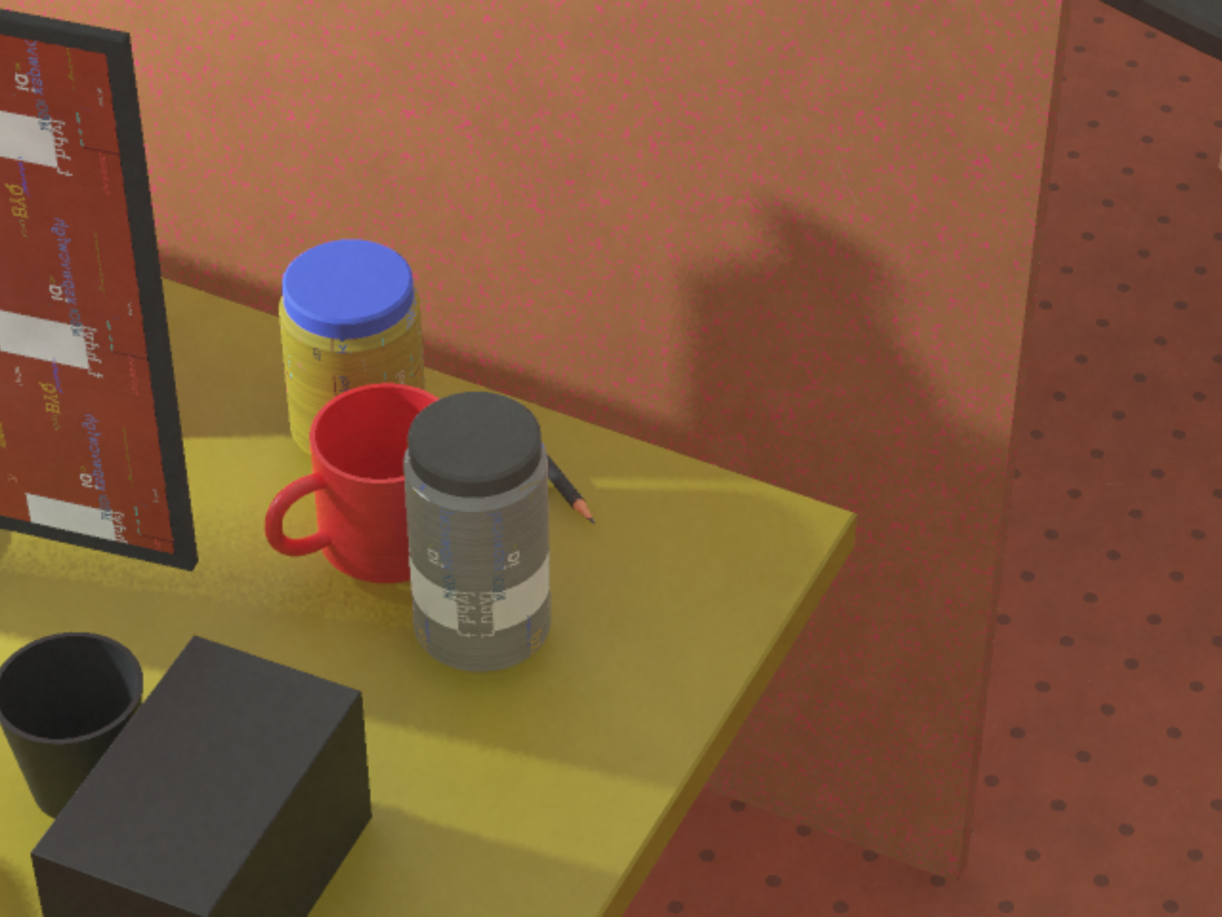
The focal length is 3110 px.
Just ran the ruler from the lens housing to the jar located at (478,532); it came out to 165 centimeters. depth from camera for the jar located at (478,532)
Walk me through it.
Depth: about 165.0 cm, as given
No estimate is needed, so the answer is 165.0 cm.
